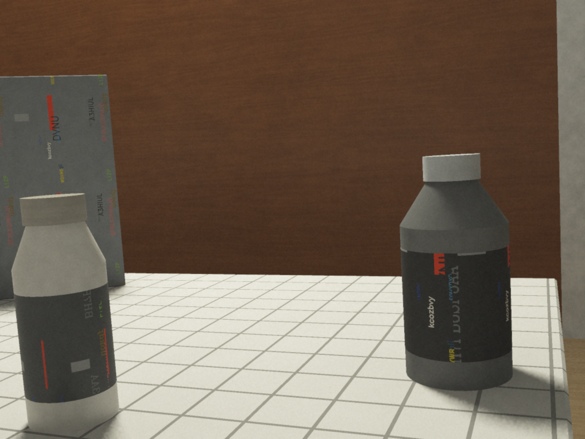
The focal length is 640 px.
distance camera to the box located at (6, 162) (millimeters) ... 621
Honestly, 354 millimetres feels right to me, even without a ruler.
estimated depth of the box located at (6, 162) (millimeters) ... 621
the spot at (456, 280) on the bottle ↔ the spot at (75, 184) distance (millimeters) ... 442
